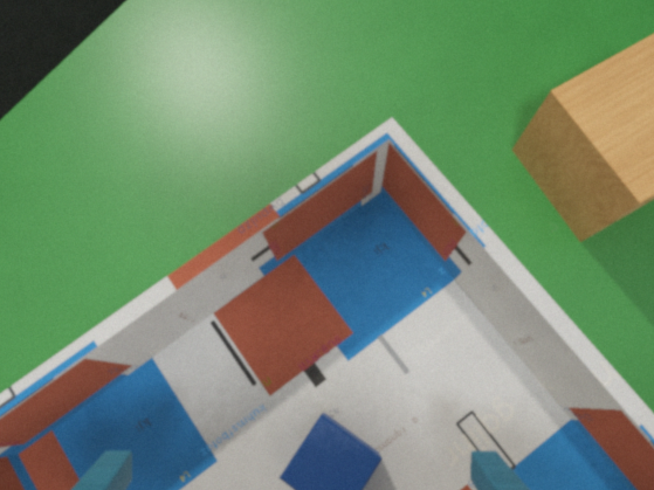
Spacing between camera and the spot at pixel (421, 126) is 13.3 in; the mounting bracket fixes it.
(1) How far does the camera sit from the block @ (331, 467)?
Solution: 10 in
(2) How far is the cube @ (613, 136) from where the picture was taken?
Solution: 10.3 in
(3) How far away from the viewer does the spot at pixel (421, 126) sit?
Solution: 13.3 in
